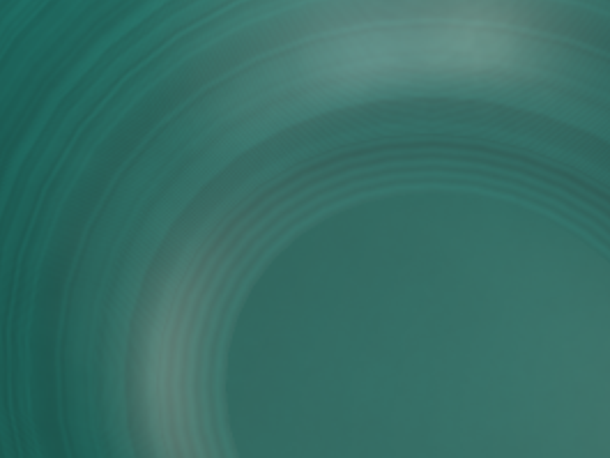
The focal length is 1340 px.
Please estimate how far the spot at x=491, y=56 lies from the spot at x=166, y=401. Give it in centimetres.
I get 7.5 centimeters.
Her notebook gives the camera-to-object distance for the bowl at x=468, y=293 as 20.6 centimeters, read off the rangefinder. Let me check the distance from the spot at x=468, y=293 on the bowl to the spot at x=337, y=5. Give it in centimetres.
Straight line: 4.8 centimeters.
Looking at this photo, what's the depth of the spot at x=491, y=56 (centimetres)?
21.6 centimeters.
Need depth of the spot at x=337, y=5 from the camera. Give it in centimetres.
The depth is 21 centimeters.
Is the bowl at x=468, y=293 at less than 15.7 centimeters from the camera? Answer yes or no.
No
